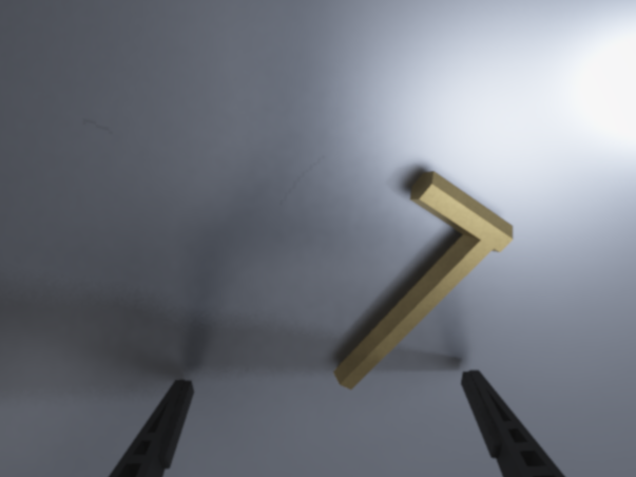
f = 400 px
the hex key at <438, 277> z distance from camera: 10 centimetres.
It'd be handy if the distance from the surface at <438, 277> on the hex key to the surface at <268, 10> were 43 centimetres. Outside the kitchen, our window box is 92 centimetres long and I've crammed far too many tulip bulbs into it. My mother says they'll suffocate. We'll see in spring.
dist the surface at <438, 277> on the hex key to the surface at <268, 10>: 7 centimetres.
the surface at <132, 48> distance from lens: 8 centimetres.
